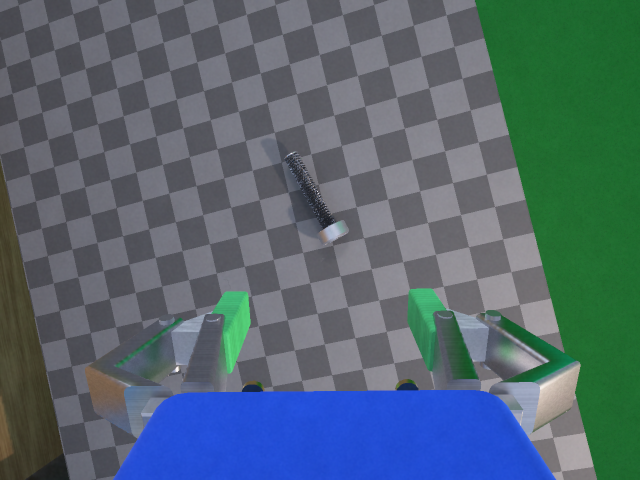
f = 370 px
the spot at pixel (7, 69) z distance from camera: 0.428 m
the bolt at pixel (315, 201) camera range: 0.358 m
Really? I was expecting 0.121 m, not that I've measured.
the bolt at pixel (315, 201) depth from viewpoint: 0.358 m
